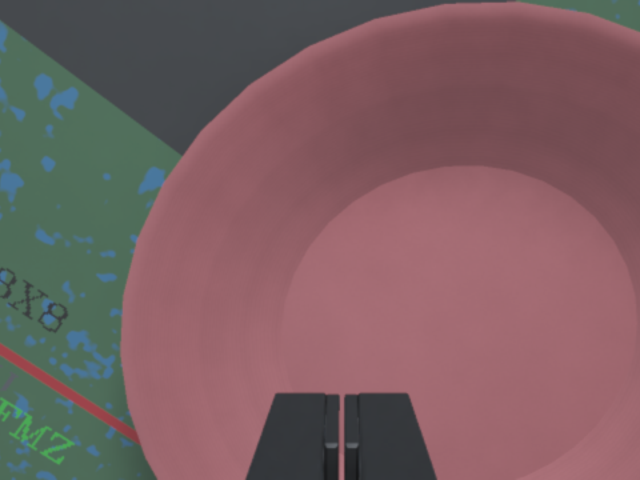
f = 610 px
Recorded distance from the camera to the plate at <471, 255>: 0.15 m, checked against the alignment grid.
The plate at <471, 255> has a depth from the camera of 0.15 m.
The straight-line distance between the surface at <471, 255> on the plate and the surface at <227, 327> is 0.06 m.
